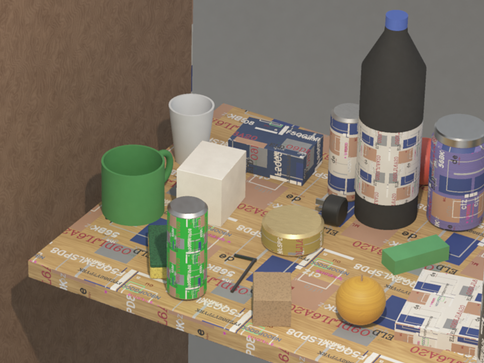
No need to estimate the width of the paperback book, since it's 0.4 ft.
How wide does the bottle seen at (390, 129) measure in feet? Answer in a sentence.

The width across the bottle seen at (390, 129) works out to 0.3 ft.

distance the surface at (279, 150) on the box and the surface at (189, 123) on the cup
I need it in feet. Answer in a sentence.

The direct distance between the surface at (279, 150) on the box and the surface at (189, 123) on the cup works out to 0.4 ft.

